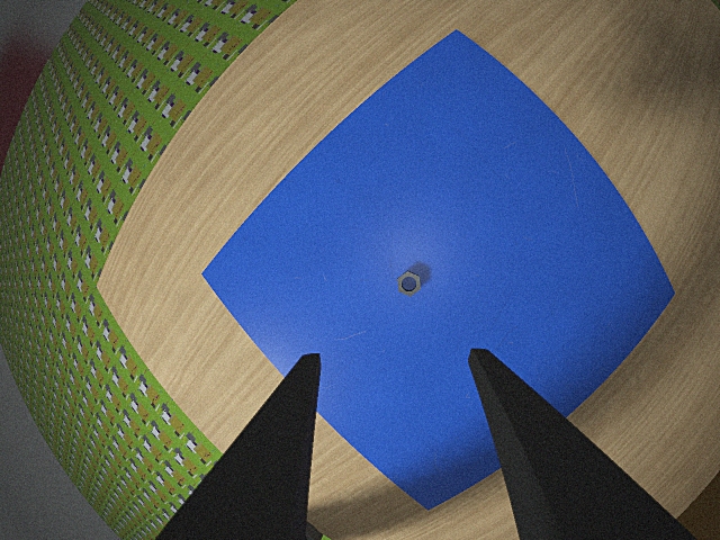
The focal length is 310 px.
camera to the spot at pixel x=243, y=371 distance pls 0.311 m
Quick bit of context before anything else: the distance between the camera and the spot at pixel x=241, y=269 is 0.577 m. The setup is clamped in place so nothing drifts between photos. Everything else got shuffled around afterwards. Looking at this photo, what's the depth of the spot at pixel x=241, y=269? 0.577 m
